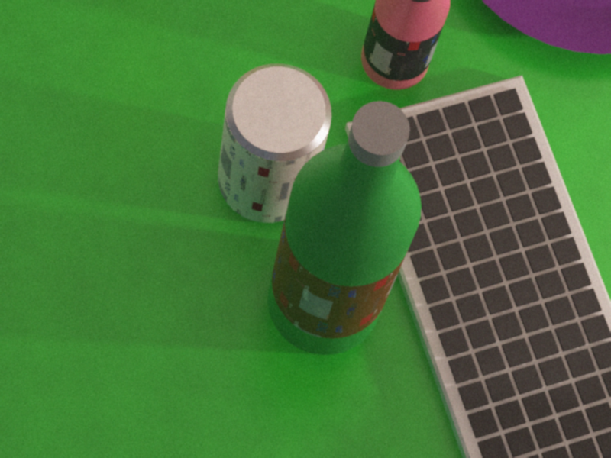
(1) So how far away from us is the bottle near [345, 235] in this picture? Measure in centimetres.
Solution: 102.8
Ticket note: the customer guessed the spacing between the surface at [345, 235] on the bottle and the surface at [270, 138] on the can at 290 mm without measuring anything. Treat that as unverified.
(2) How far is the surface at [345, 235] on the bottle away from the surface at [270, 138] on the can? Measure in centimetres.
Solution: 13.2
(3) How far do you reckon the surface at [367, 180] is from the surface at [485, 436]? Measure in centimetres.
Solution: 28.2
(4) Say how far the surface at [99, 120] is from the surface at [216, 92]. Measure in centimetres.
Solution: 8.3
